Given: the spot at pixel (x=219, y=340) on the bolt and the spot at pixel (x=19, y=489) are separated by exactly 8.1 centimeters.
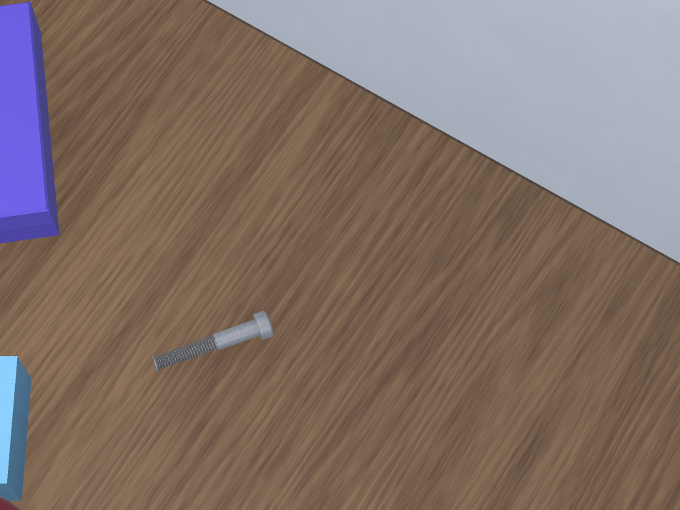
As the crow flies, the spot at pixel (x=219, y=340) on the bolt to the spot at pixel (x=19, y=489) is 8.1 centimeters.
